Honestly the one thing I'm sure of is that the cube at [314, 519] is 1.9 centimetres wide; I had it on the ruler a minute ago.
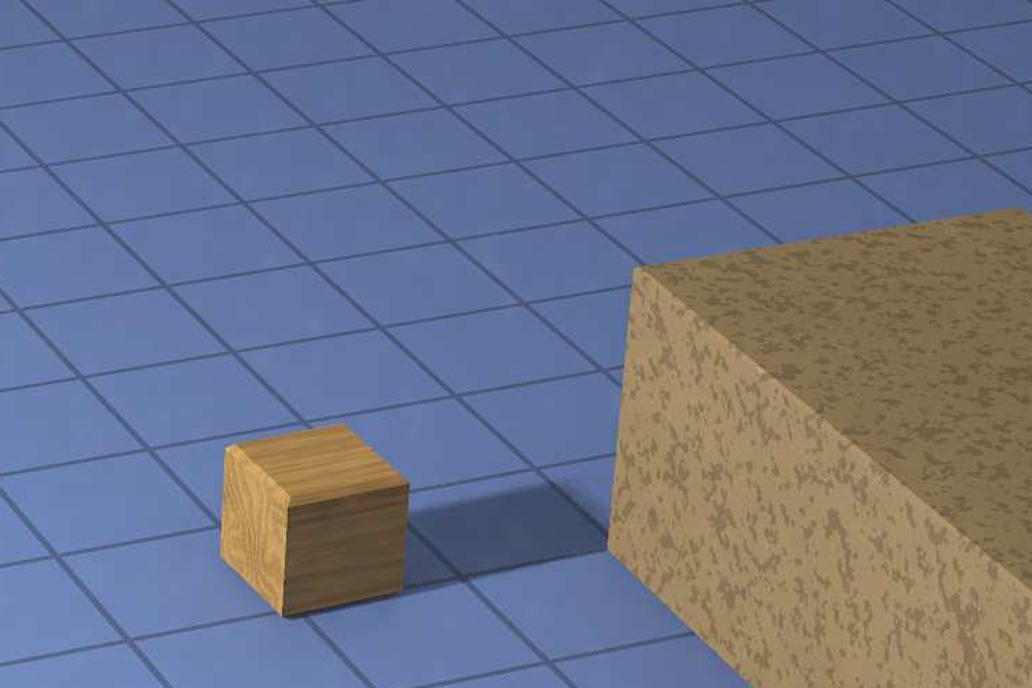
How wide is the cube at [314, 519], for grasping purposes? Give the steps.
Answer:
Actual size: about 1.9 cm, as given
There's nothing to calculate: the width is 1.9 cm.
